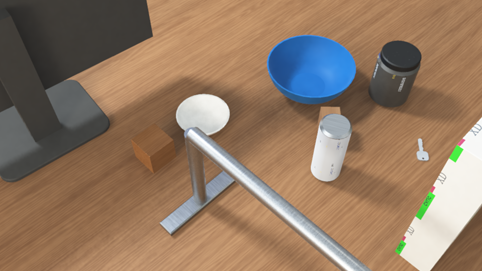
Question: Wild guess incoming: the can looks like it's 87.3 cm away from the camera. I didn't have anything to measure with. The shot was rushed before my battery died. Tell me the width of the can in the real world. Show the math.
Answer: Distance from the camera ~ 82.3 cm
Opposite edges: (315, 144), (346, 150)
Size in the image = sqrt((346 - 315)**2 + (150 - 144)**2) = 32 px
Focal length ~ 500 px
Real size = distance from the camera * size in the image / focal length = 82.3 * 32 / 500 = 5.3 cm
